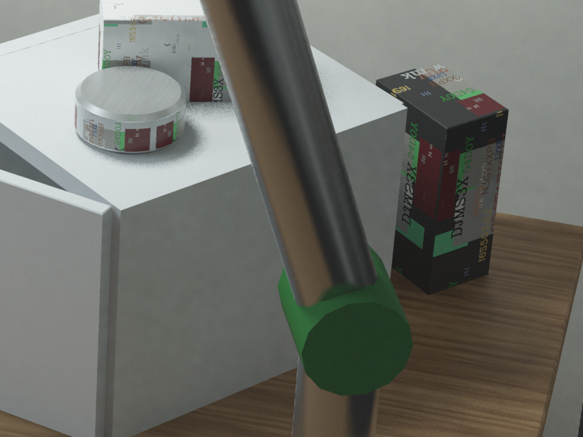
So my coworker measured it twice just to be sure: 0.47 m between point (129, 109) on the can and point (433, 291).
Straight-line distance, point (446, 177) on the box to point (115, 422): 0.44 m.
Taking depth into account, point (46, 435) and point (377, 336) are 0.41 m apart.
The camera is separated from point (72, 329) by 2.44 m.
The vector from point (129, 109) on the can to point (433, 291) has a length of 0.47 m.
